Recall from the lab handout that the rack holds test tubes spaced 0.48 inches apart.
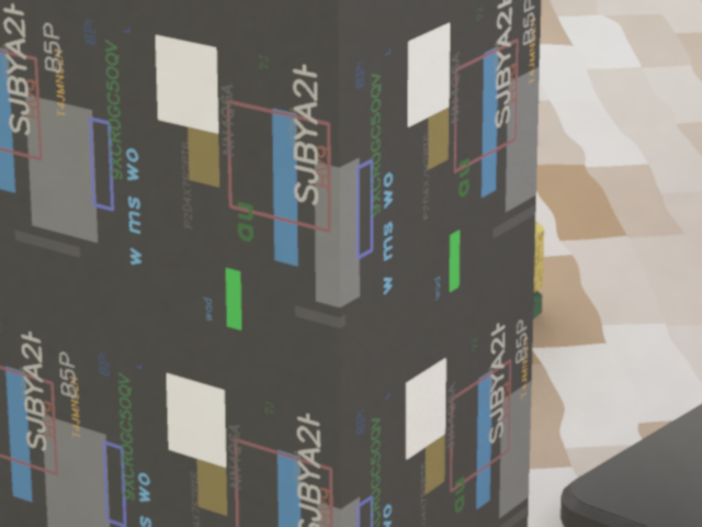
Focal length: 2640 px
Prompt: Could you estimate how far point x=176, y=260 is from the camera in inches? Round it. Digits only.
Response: 17

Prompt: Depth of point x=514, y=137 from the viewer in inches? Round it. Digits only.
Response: 17

